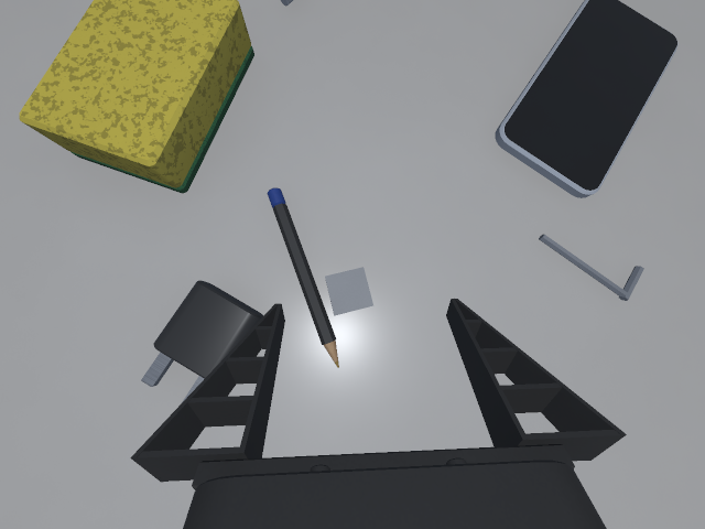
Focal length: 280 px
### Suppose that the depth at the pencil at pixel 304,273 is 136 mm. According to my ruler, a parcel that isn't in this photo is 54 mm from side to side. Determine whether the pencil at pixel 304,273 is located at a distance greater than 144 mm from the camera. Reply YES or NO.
NO

